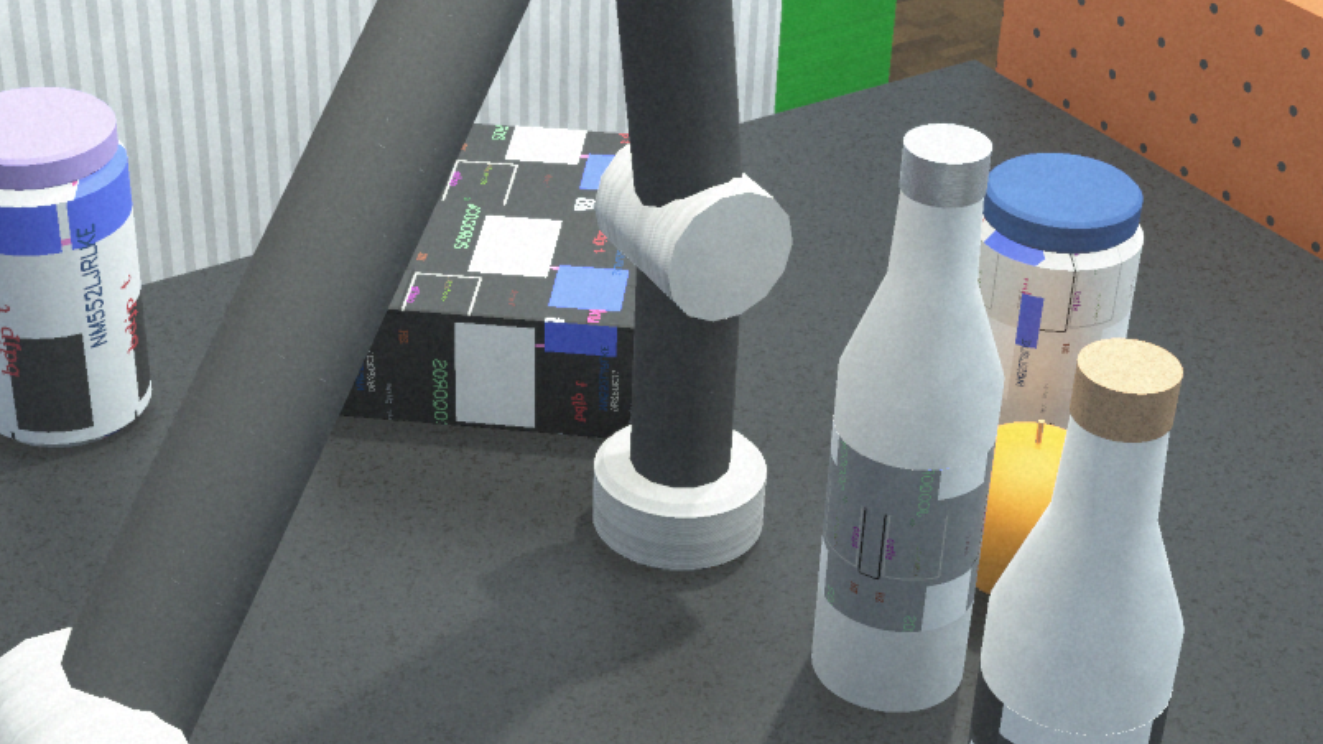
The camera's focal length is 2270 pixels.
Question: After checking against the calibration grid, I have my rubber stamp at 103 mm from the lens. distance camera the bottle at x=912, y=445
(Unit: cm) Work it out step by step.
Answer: Actual size ≈ 5.8 cm
Endpoints: (835, 409), (997, 425)
Apparent size = √((997 − 835)² + (425 − 409)²) = 163 px
Distance from the camera = focal length × actual size / apparent size = 2270 × 5.8 / 163 = 80.8 cm
